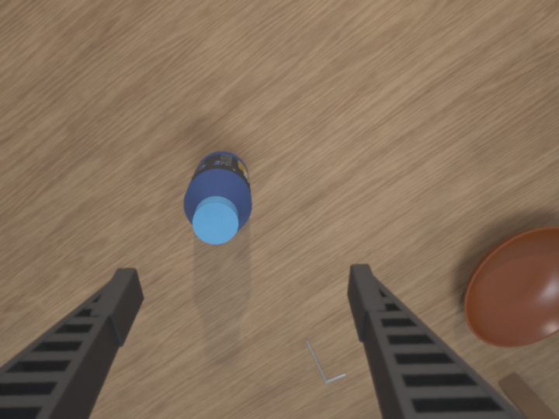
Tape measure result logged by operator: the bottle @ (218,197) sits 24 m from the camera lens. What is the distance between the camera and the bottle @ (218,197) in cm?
About 23.5 cm, going by the photo. Is 24 m a typo?

